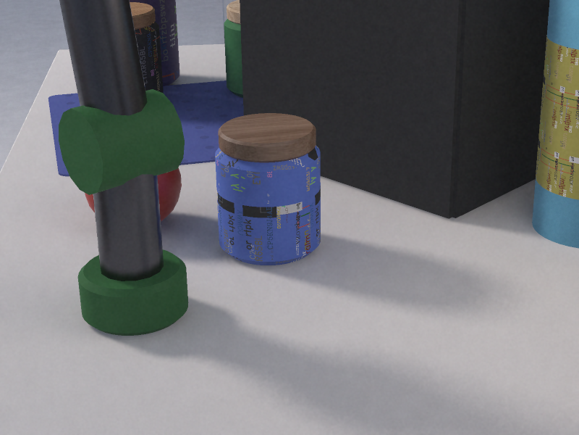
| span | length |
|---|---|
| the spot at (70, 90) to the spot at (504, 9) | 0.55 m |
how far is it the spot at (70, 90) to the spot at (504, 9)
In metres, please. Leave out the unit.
0.55
